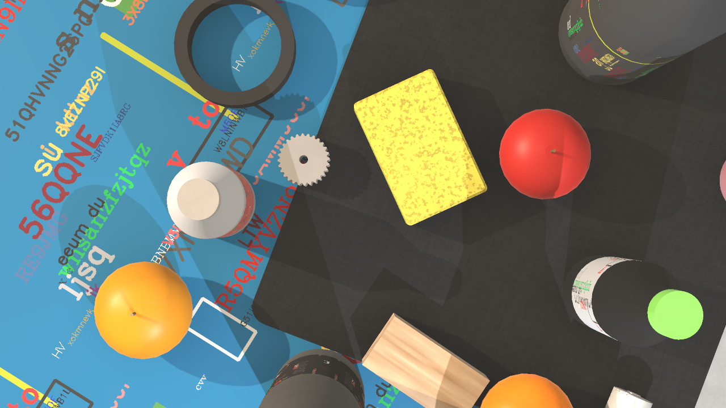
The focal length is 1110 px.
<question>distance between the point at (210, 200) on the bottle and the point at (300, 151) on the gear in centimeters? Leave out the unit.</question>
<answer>12.2</answer>
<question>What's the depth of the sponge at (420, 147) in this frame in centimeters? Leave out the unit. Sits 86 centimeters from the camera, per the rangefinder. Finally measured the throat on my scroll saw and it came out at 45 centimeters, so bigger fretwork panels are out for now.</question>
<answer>86</answer>
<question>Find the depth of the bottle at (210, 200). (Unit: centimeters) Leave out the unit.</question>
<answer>77.3</answer>
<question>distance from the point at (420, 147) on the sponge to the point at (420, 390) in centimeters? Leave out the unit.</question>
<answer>18.7</answer>
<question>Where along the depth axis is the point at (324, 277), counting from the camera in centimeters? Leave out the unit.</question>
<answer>89.2</answer>
